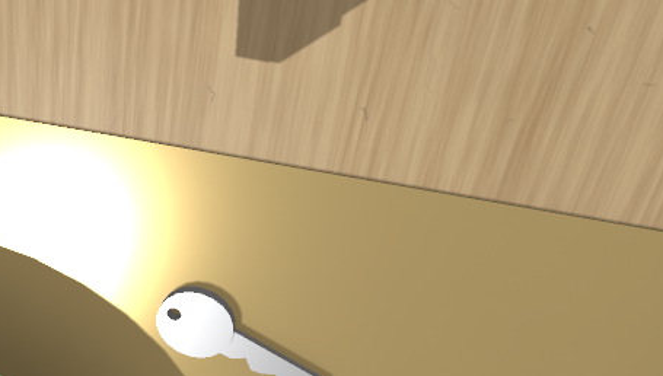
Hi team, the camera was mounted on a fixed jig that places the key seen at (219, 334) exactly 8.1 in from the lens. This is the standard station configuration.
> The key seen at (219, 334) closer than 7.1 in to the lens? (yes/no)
no
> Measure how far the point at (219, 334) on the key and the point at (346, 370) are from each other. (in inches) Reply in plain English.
I get 1.6 in.
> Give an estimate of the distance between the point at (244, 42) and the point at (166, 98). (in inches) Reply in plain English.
1 in
